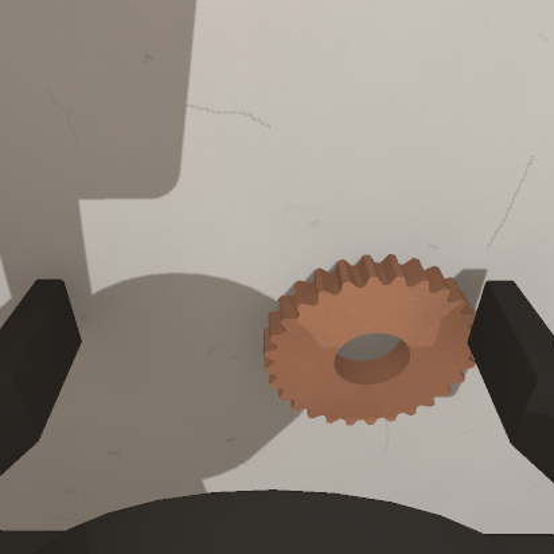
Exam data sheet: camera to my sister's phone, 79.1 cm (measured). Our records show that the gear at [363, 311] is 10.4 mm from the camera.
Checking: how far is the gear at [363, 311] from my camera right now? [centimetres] Roughly 10.4 cm. The 10.4 mm figure must have the wrong number or unit.
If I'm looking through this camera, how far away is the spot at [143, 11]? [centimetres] 7.3 cm.
